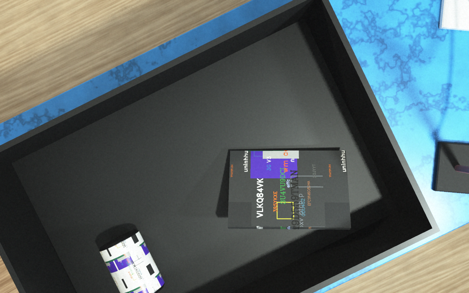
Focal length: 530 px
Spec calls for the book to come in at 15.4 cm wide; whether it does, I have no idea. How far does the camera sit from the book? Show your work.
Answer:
Actual size ≈ 14.0 cm
Endpoints: (289, 150), (289, 229)
Apparent size = 229 − 150 = 79 px
Depth = focal length × actual size ÷ apparent size = 530 × 14.0 ÷ 79 = 93.9 cm
